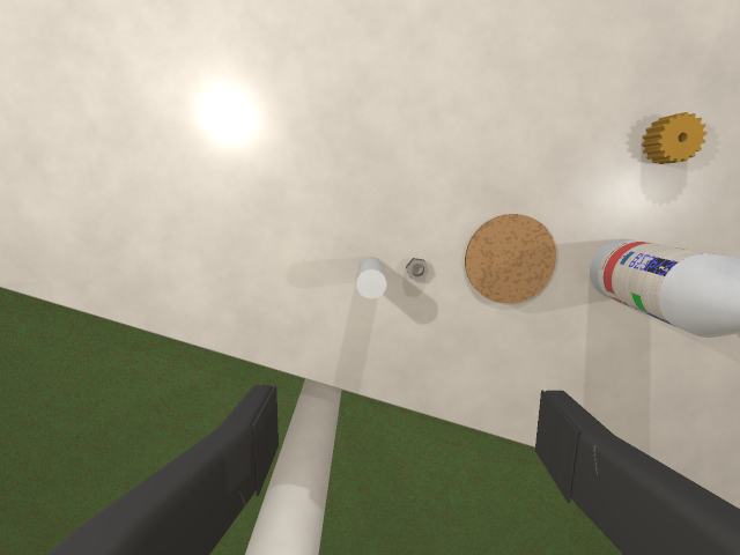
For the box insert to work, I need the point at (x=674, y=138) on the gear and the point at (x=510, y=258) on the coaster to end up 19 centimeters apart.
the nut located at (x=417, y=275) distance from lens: 38.1 centimeters
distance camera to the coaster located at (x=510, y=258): 37.9 centimeters
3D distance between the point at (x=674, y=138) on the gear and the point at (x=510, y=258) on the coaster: 16.9 centimeters
